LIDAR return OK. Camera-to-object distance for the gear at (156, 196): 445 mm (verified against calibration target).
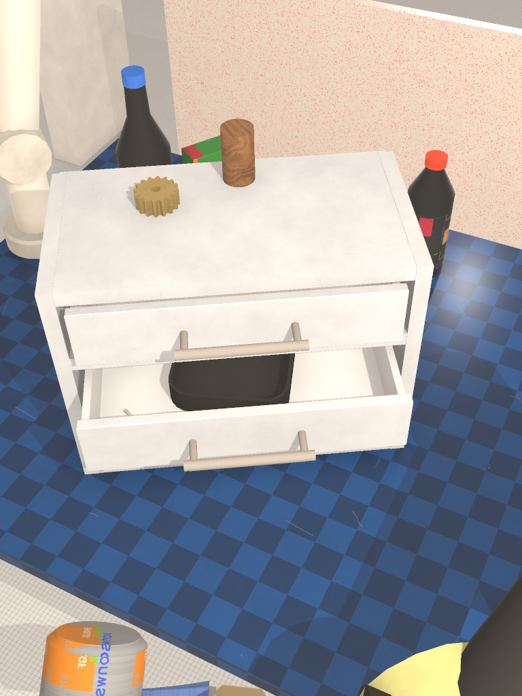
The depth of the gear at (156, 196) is 445 mm.
